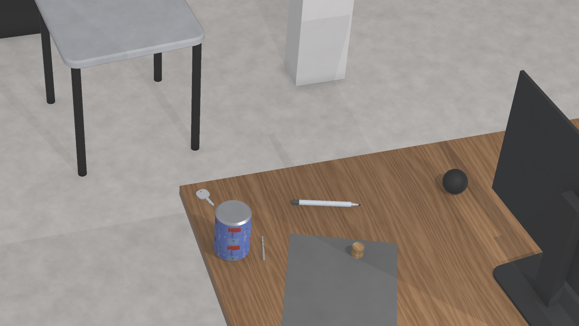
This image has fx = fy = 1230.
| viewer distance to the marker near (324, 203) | 2.65 metres. |
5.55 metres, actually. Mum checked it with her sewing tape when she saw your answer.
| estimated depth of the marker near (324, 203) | 5.55 metres. |
